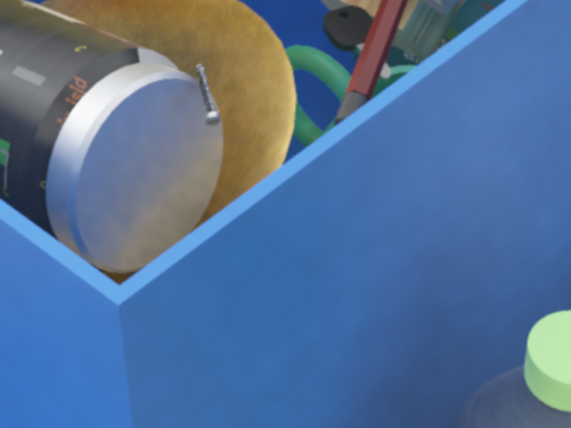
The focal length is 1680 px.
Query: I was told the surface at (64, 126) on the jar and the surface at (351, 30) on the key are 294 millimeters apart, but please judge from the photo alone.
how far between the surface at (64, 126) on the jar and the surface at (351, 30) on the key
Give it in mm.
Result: approximately 160 millimeters
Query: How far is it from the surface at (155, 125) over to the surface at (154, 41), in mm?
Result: approximately 115 millimeters
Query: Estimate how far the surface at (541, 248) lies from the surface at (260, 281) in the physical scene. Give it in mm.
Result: approximately 189 millimeters
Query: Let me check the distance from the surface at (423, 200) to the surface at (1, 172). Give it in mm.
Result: approximately 150 millimeters
